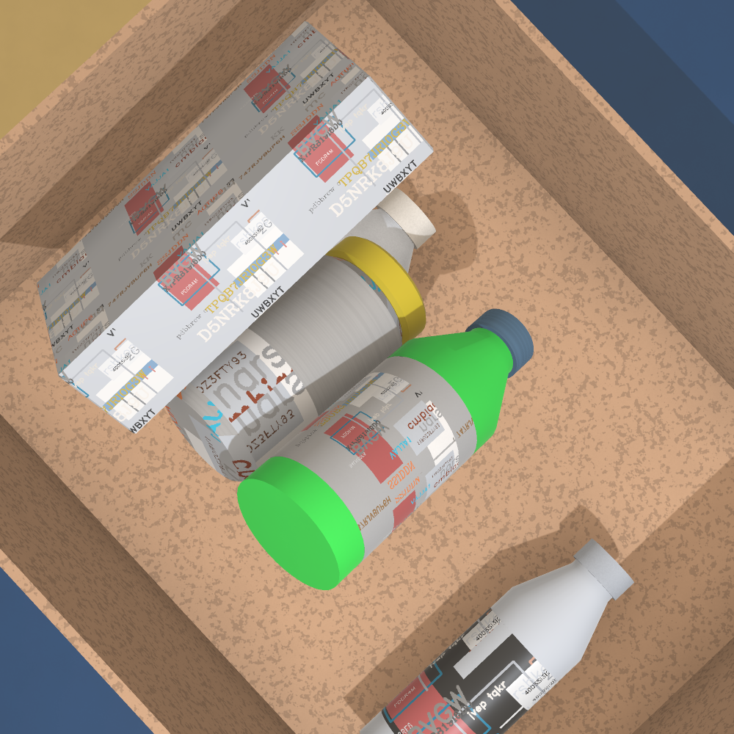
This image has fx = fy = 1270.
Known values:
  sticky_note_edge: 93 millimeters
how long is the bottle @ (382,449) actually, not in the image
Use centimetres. 15.3
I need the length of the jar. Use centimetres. 12.2
